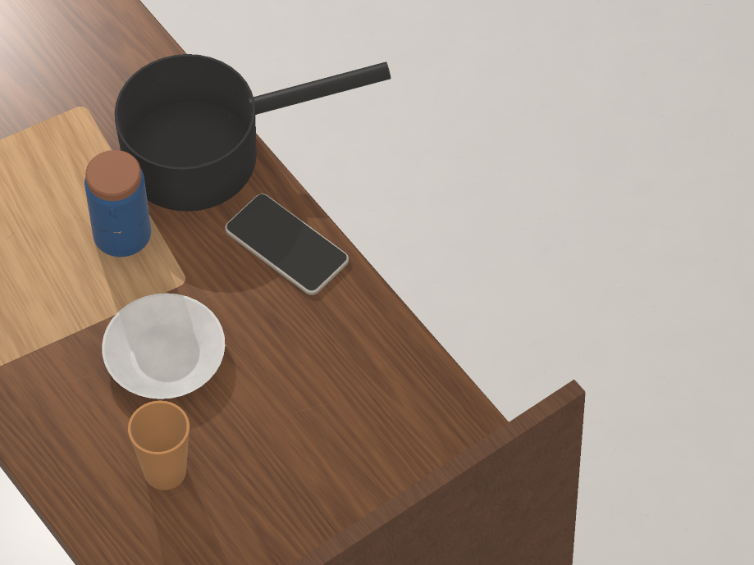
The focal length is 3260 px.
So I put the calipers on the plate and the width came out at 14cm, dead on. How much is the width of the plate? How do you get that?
Physical size = 14.0 cm (as stated)
Answer: 14.0 cm
